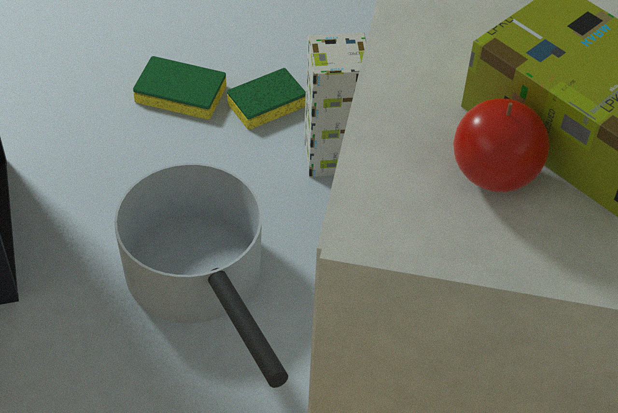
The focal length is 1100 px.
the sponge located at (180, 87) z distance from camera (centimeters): 151
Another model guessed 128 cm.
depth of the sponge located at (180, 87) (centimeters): 151
